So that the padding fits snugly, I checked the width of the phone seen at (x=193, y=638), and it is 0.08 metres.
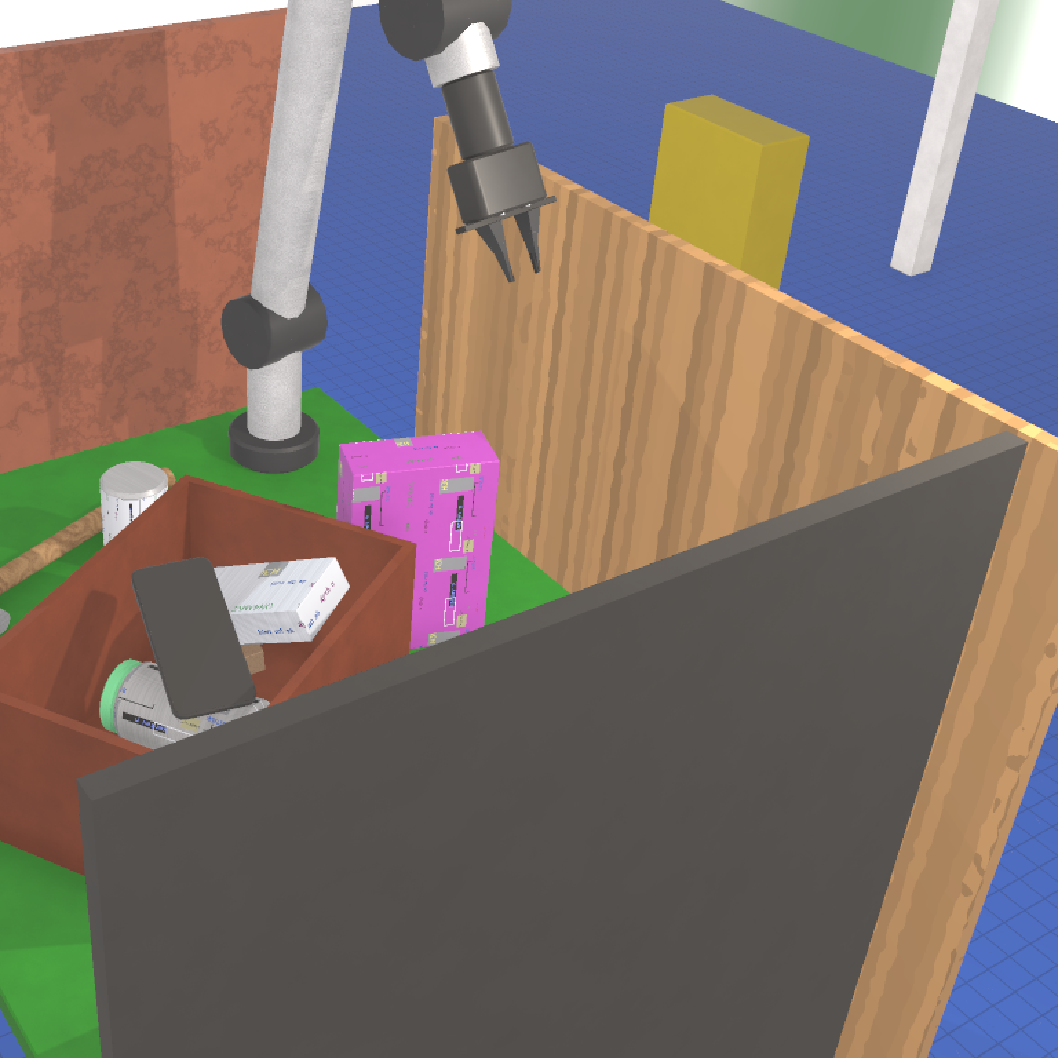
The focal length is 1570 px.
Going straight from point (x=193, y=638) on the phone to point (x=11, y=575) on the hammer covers 0.38 metres.
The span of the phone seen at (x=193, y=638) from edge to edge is 0.08 metres.
